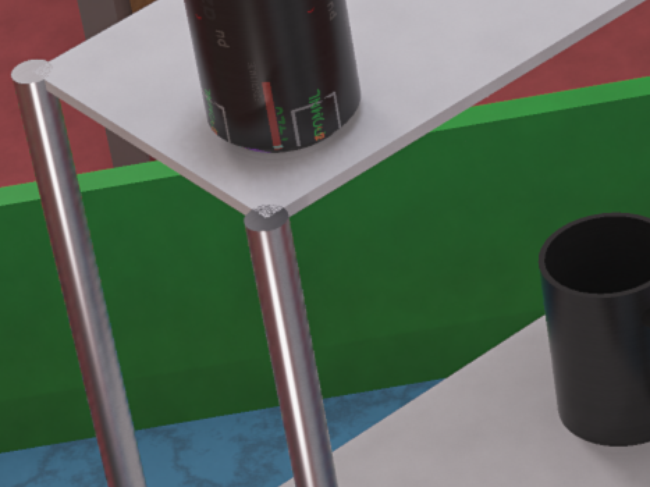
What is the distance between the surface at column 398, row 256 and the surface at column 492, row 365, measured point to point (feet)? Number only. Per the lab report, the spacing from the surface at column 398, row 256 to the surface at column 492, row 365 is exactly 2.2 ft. 2.2
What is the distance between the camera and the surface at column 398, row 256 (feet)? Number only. 9.8
